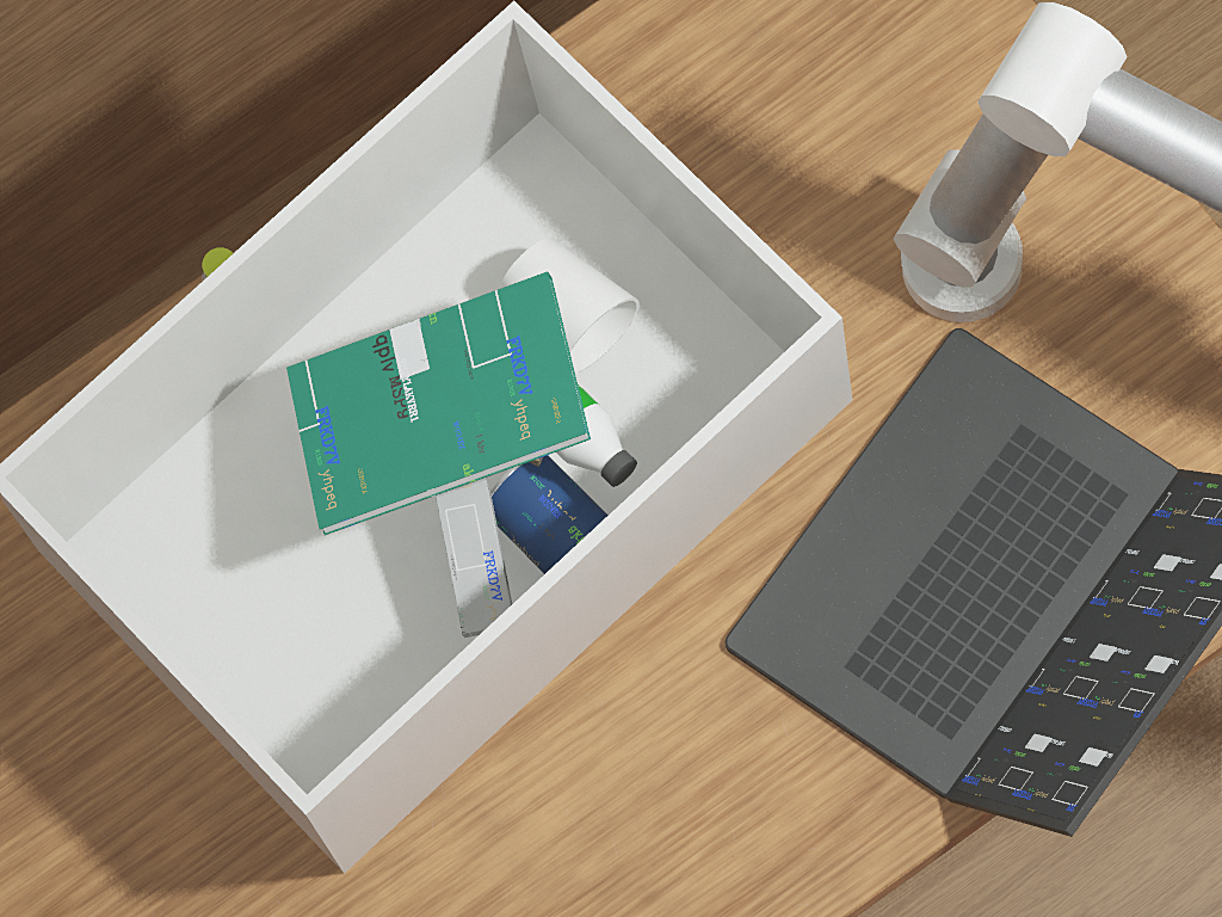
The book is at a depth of 4 m.
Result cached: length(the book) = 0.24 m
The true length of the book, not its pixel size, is 0.24 m.
